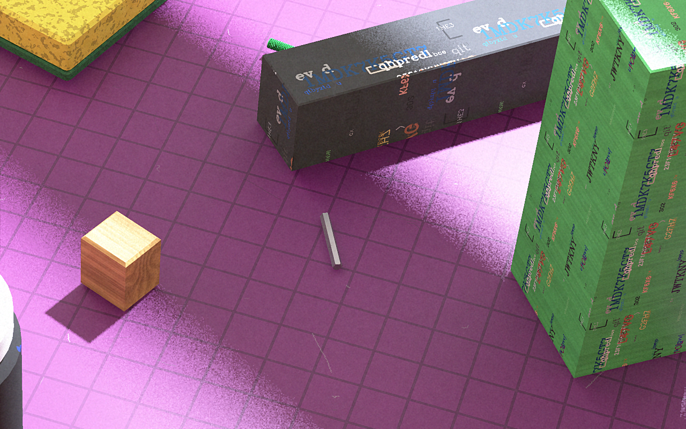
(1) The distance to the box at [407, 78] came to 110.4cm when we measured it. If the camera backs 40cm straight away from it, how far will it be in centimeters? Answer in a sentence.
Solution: Going by the figure you gave, it's 150.4cm.
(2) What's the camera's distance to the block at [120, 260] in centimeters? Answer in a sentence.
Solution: The camera is 101.4cm from the block at [120, 260].
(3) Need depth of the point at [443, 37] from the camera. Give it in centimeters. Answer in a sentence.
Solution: The camera is 112.6cm from the point at [443, 37].
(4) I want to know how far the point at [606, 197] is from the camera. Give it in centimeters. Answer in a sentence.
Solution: That's 95.9cm.
